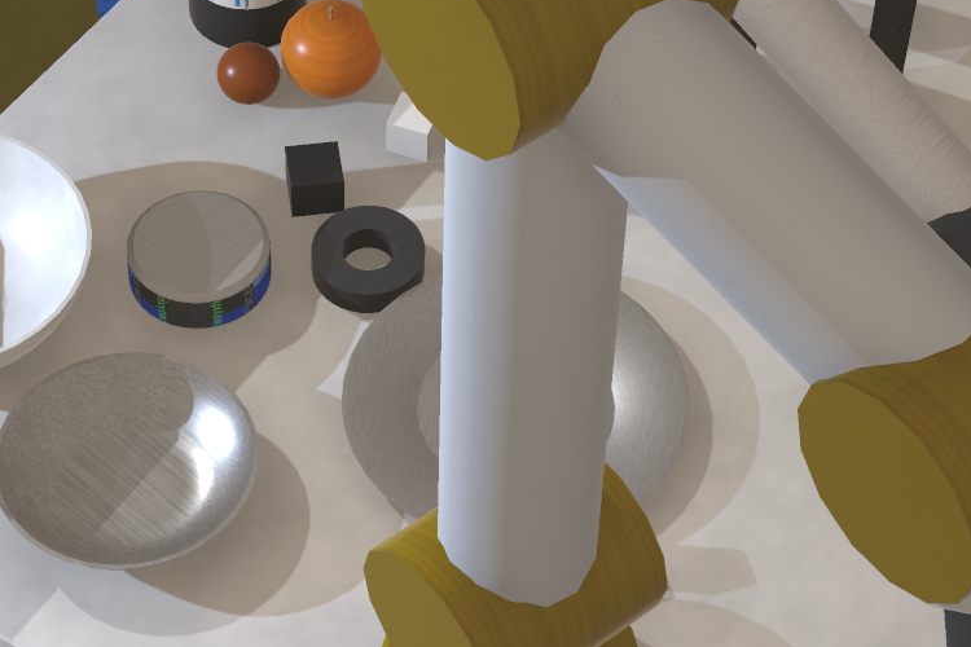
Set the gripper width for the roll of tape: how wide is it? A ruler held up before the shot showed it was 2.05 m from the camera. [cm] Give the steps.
Distance from the camera = 205.0 cm (given)
Opposite edges: (312, 259), (424, 259)
Apparent size = 424 - 312 = 112 px
Focal length: about 3200 px
True size = distance from the camera * apparent size / focal length = 205.0 * 112 / 3200 = 7.2 cm
